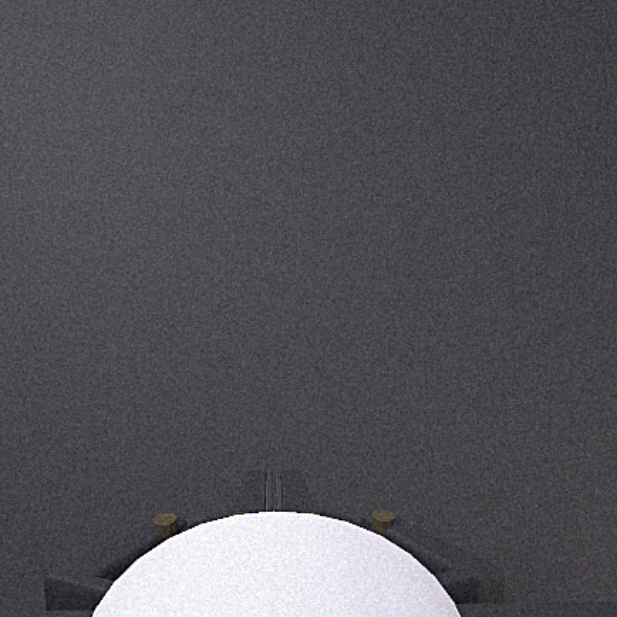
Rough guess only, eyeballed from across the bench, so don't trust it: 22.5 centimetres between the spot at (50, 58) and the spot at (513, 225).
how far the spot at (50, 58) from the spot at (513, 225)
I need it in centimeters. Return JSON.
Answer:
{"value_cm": 19.5}
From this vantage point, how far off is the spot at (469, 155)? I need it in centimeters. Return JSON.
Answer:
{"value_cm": 23.3}
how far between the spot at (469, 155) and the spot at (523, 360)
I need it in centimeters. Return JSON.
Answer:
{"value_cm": 8.8}
